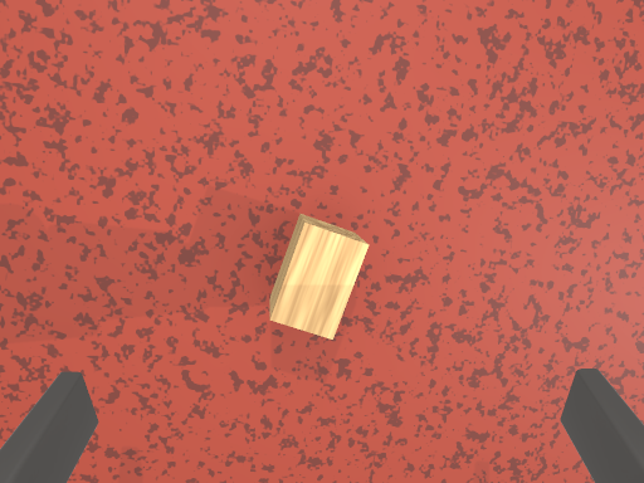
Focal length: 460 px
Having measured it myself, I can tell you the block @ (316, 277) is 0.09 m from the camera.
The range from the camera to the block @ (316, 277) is 0.09 m.
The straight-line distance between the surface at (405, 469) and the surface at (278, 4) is 0.11 m.
